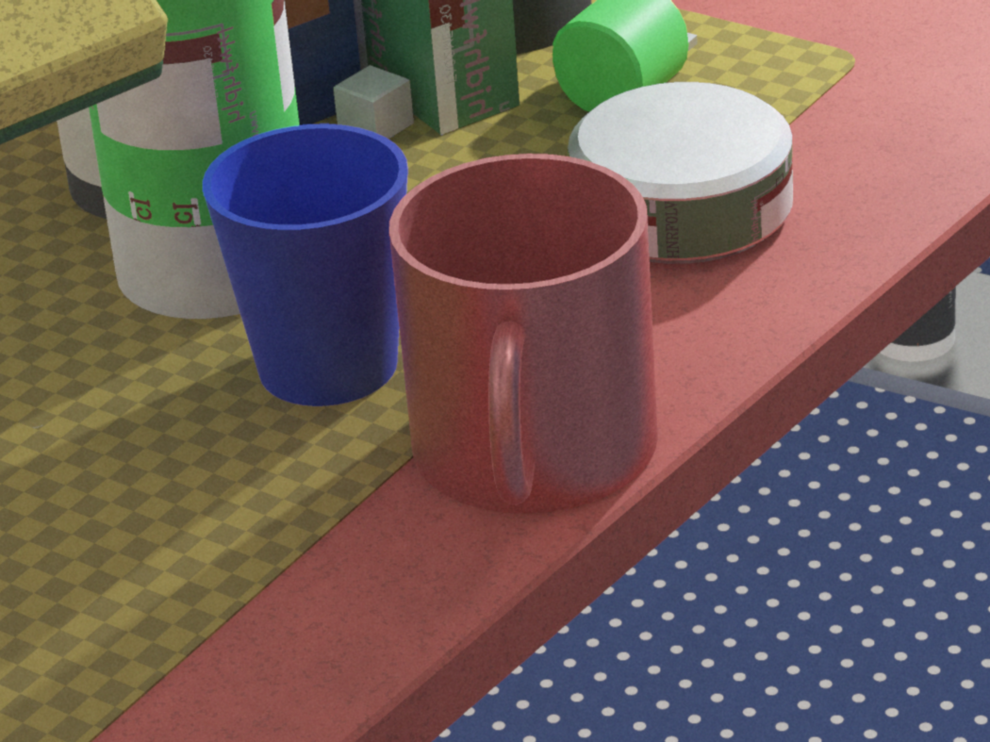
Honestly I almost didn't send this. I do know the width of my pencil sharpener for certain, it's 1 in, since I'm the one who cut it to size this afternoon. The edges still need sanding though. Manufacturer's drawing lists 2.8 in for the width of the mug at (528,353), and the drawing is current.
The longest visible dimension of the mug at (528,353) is 4.1 in.
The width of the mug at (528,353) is 2.8 in.
